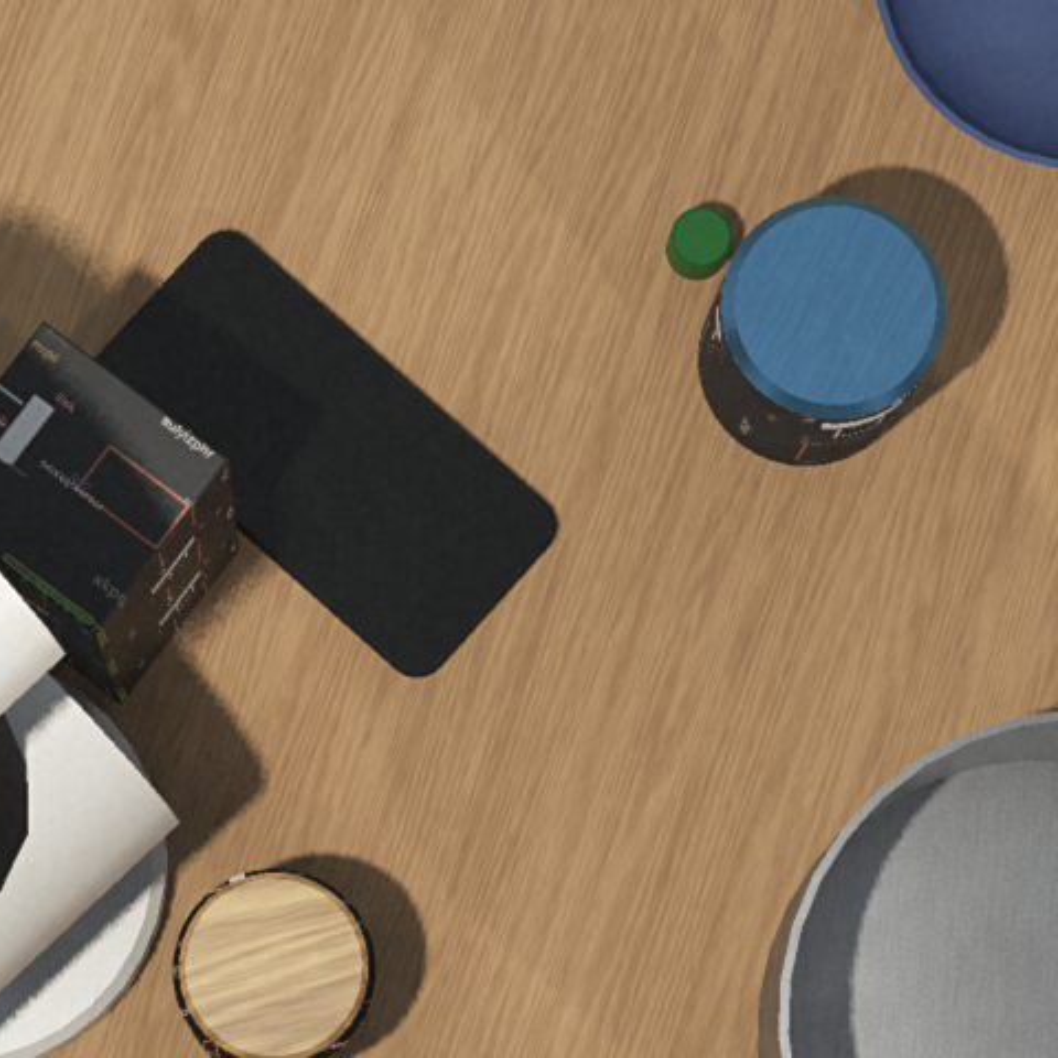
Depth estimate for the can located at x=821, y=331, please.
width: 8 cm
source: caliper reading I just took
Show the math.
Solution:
True span ≈ 8.0 cm (from the question)
Edge pixels: (728, 270), (911, 392)
Apparent span = √((911 - 728)² + (392 - 270)²) = 220 px
Focal length ≈ 5100 px
Depth = focal length · true span / apparent span = 5100 · 8.0 / 220 = 185.5 cm
